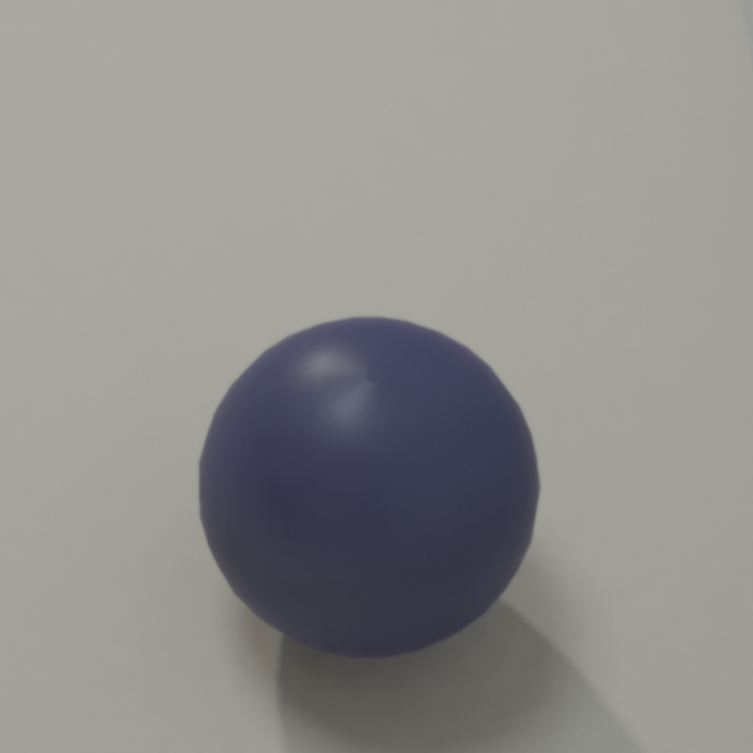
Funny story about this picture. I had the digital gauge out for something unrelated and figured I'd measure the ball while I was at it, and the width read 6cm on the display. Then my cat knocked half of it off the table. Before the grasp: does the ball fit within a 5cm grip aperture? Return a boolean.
false
